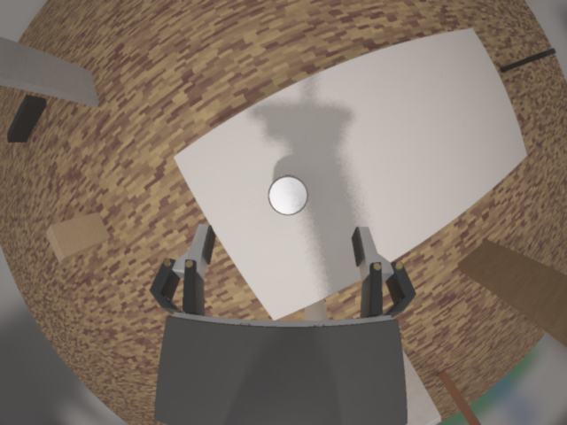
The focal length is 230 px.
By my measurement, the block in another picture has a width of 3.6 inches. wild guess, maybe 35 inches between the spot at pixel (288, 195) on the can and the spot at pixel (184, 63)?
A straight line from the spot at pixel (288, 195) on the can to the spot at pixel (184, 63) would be 53.5 inches long.
